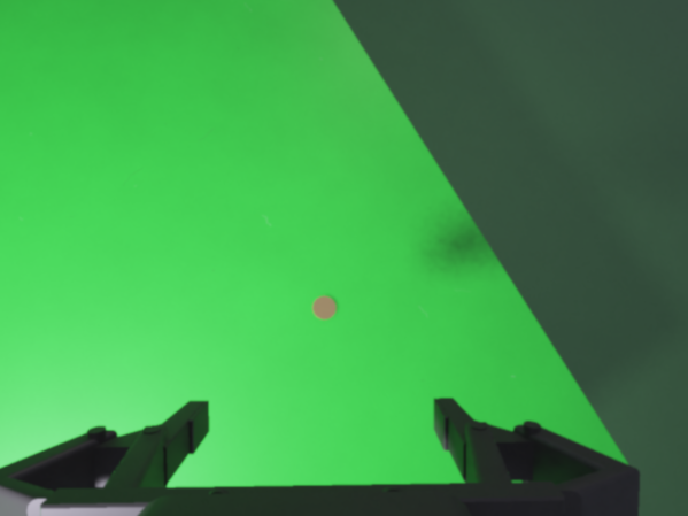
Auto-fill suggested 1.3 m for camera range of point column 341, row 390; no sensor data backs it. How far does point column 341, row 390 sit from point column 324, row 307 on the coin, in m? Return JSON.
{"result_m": 0.063}
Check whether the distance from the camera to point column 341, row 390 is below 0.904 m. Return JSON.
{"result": true}
